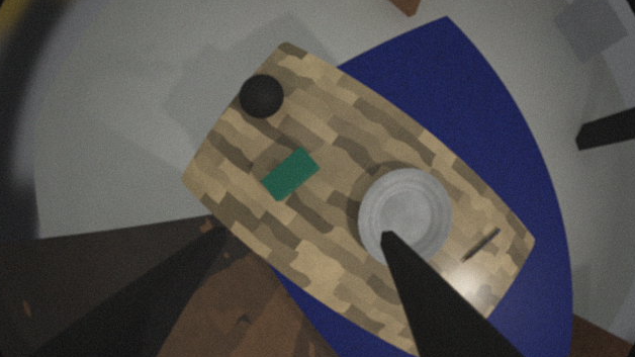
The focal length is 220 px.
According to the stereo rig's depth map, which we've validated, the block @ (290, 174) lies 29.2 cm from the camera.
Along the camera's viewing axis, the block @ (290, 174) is 29.2 cm out.
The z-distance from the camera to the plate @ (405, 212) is 30.4 cm.
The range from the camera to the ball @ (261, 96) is 27.4 cm.
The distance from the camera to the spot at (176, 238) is 52.6 cm.
